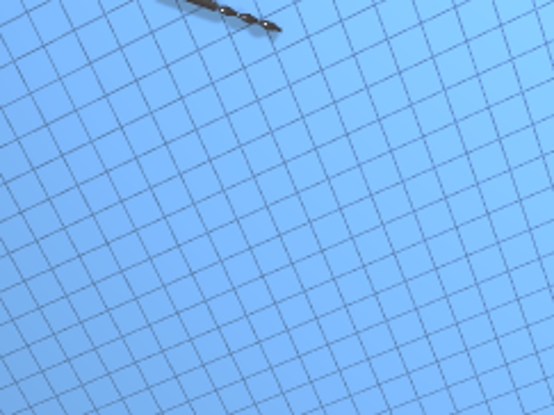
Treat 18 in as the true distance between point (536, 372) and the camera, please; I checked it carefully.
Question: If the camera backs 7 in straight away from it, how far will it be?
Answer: 25 in

